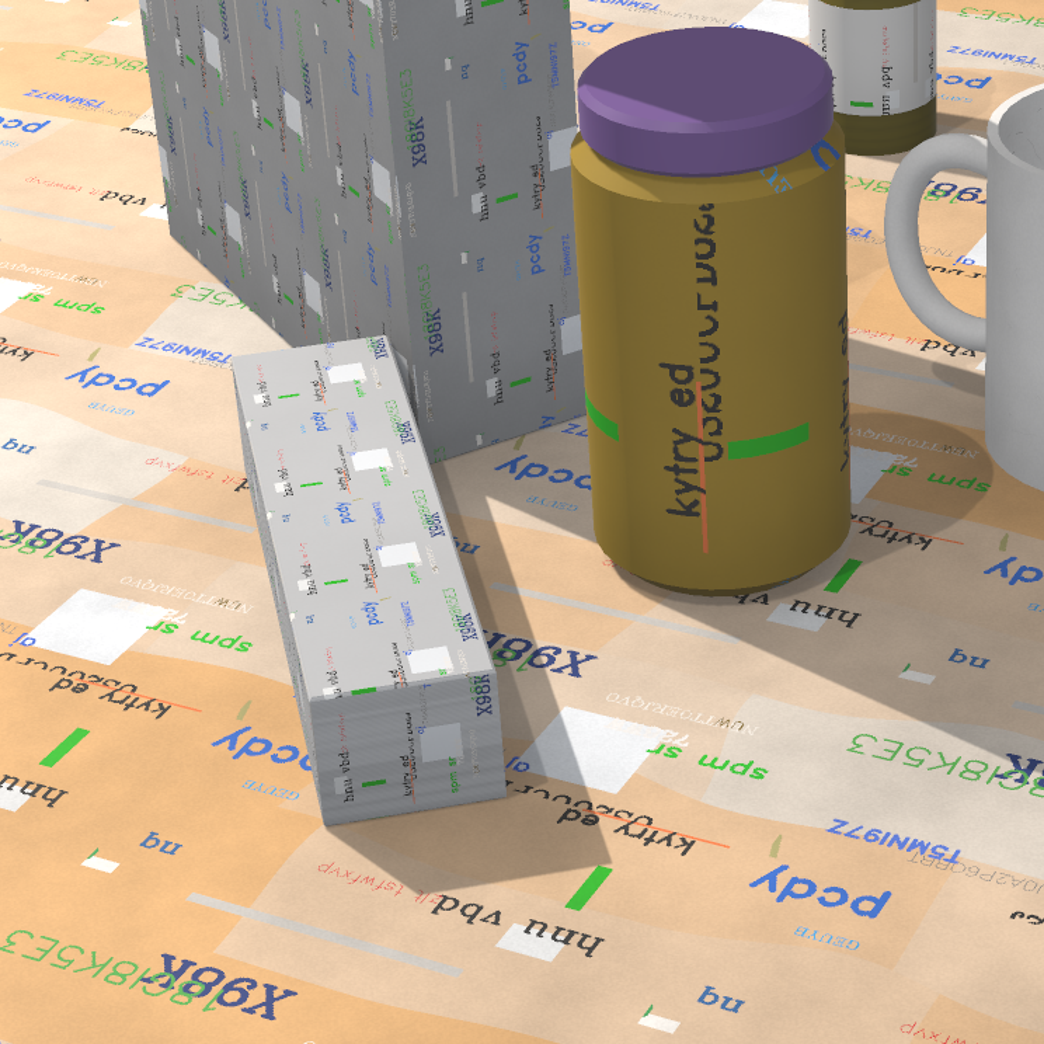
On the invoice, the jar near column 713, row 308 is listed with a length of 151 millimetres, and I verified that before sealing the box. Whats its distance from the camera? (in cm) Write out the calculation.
Real span ≈ 15.1 cm (given)
Opposite edges: (702, 27), (725, 596)
Span in pixels = √((725 - 702)² + (596 - 27)²) = 569 px
Focal length ≈ 3300 px
Depth = focal length × real span / span in pixels = 3300 × 15.1 / 569 = 87.6 cm
